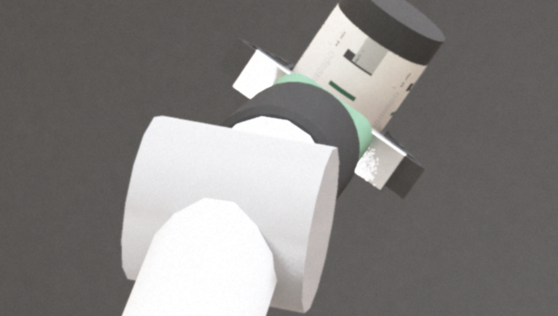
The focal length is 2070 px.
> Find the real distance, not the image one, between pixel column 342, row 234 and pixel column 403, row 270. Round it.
Straight line: 7 cm.
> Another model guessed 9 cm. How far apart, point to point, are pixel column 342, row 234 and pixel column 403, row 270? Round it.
Straight line: 7 cm.
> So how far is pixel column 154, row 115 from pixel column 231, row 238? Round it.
About 142 cm.
